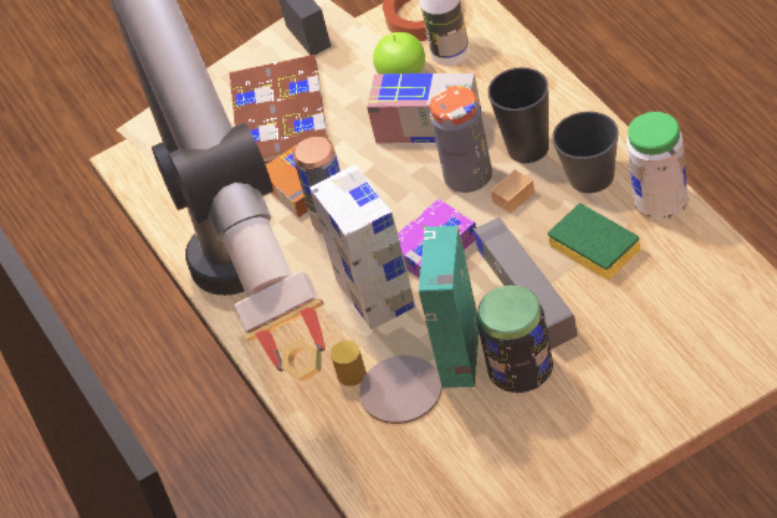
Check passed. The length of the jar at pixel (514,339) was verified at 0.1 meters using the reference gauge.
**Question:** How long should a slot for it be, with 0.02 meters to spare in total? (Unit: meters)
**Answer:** 0.12 meters

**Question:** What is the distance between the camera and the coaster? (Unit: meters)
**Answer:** roughly 1.98 meters

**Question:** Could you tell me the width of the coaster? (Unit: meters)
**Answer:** roughly 0.08 meters

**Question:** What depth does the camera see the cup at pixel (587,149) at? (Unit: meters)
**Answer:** roughly 2.11 meters

